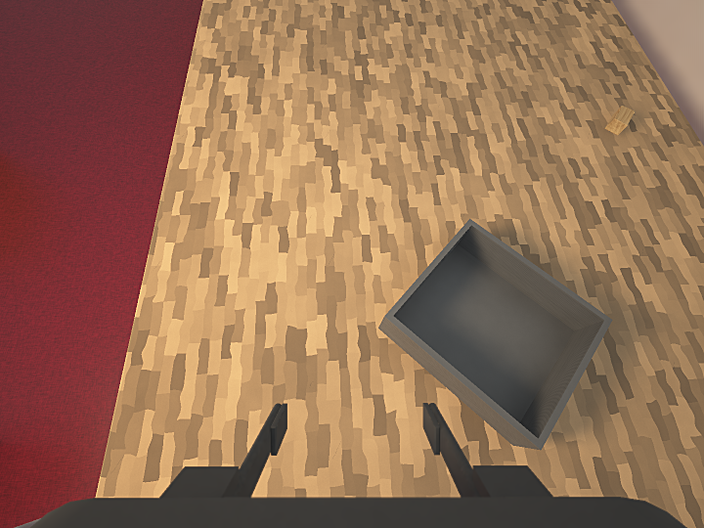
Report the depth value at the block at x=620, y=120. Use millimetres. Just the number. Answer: 474
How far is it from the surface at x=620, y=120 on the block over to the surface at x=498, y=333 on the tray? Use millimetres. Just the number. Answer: 378
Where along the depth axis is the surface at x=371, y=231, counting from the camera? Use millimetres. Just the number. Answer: 399
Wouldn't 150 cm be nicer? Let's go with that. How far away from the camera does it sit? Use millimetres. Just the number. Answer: 399
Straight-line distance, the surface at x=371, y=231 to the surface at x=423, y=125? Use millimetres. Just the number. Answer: 192
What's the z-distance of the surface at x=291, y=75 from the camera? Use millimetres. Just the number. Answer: 503
